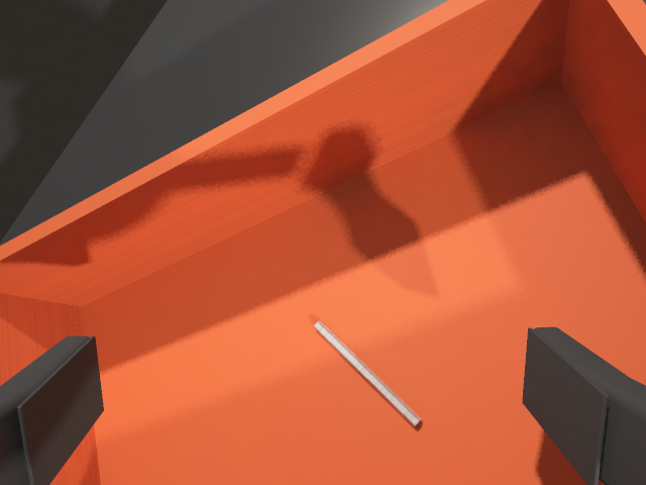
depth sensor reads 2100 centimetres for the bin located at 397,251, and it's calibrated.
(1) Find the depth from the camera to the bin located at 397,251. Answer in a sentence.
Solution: About 18.5 centimetres, going by the photo. Is 2100 centimetres a typo?
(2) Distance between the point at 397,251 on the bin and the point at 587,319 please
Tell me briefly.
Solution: Around 6.5 centimetres, point to point.
